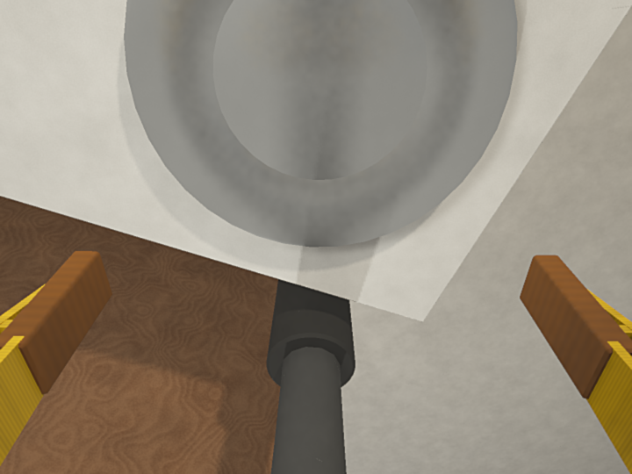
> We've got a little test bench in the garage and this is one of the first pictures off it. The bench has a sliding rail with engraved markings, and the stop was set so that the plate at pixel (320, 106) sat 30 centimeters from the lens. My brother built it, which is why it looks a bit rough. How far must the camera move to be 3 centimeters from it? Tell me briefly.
That would be 27 centimeters.
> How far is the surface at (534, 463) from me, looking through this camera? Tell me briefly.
The distance between the lens and the surface at (534, 463) is 162.7 centimeters.
